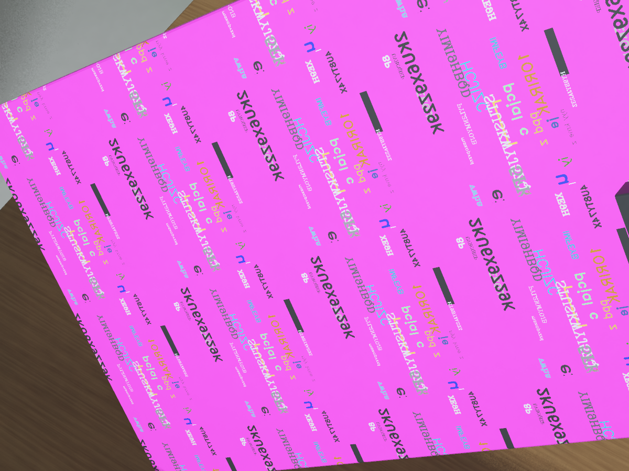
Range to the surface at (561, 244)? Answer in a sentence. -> The camera is separated from the surface at (561, 244) by 0.334 m.
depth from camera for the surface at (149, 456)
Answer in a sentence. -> The camera sees the surface at (149, 456) at a depth of 0.475 m.
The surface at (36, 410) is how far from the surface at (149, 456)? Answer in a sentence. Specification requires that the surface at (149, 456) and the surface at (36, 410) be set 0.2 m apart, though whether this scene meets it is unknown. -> The segment joining the surface at (149, 456) and the surface at (36, 410) has a length of 0.193 m.
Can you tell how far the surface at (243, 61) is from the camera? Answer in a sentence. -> The surface at (243, 61) is at a depth of 0.361 m.
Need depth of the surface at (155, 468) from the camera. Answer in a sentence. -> The surface at (155, 468) is at a depth of 0.477 m.
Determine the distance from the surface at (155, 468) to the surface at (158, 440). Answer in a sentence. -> The straight-line distance between the surface at (155, 468) and the surface at (158, 440) is 0.018 m.
